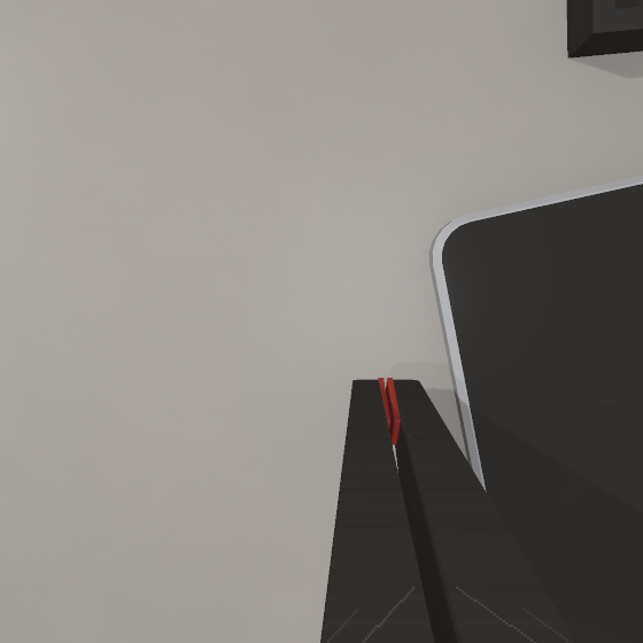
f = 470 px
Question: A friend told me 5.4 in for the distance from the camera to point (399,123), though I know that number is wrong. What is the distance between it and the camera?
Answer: 4.8 in

